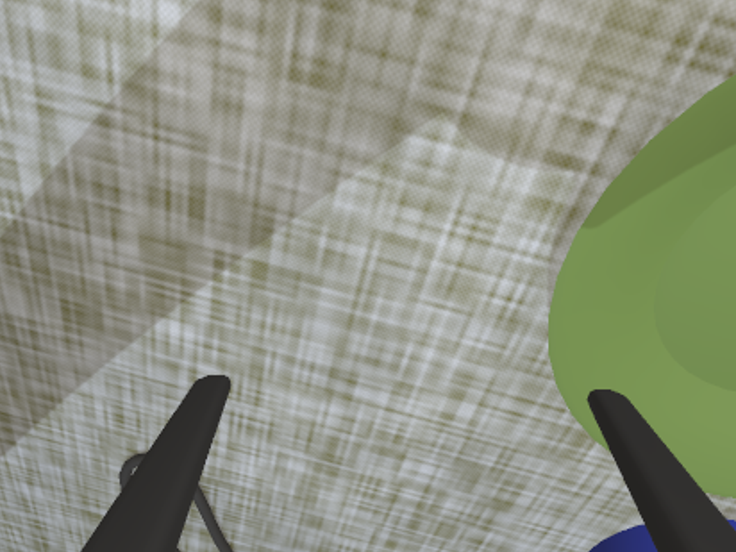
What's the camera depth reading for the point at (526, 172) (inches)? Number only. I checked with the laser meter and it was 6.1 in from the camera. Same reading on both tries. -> 6.1
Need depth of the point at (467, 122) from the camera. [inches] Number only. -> 5.9
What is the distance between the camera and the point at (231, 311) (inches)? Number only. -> 7.9
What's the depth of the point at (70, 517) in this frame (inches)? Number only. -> 12.1
